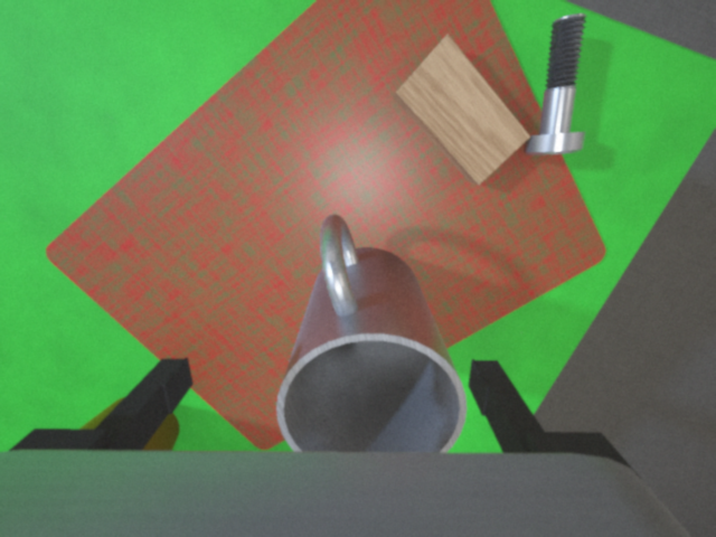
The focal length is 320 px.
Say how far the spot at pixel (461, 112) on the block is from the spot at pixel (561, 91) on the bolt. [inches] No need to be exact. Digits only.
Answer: 2
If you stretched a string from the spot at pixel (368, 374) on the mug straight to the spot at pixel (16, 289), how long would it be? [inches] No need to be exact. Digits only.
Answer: 11
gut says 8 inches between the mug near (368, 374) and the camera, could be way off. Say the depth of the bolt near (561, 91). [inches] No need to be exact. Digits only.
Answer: 7
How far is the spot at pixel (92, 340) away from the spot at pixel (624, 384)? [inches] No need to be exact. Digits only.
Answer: 60
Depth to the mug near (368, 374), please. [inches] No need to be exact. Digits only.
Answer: 9
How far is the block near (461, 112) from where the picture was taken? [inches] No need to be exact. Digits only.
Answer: 7
